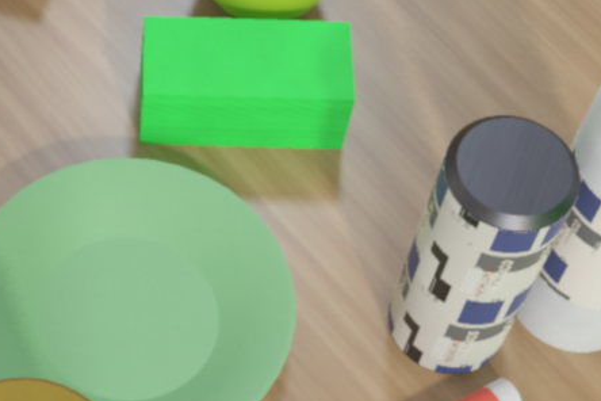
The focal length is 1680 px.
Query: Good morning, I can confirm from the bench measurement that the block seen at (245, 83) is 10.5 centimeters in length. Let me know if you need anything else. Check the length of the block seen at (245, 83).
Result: That's given as 10.5 centimeters.
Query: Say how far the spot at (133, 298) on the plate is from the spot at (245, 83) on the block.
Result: Straight line: 12 centimeters.
